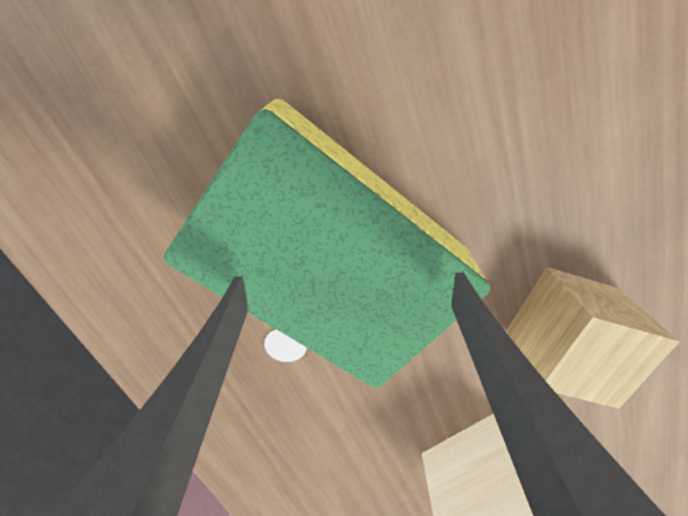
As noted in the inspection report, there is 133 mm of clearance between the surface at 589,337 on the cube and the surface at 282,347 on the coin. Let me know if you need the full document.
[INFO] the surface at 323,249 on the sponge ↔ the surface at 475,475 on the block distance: 153 mm.
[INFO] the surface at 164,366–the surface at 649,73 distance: 245 mm.
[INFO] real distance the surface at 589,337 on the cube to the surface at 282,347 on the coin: 133 mm.
